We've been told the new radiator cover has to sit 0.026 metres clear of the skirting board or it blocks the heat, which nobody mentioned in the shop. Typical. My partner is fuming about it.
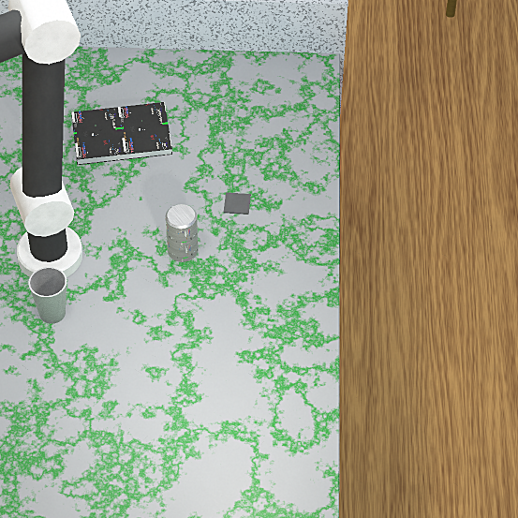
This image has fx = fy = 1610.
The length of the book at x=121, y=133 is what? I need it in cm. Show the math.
Depth ≈ 366.3 cm
Opposite edges: (74, 138), (168, 128)
Apparent size = √((168 − 74)² + (138 − 128)²) = 95 px
Actual size = depth × apparent size / focal length = 366.3 × 95 / 1610 = 21.6 cm
